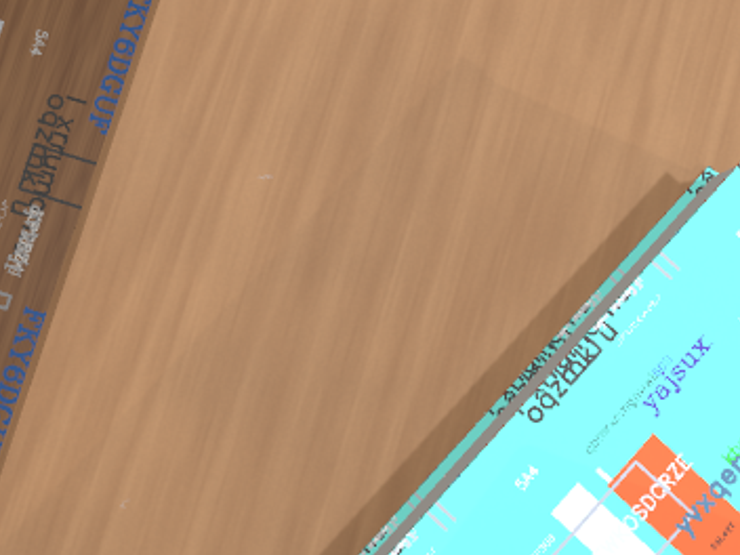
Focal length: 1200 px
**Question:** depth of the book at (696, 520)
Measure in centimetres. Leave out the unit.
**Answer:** 22

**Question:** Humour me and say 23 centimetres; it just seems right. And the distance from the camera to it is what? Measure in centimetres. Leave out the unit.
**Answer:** 22

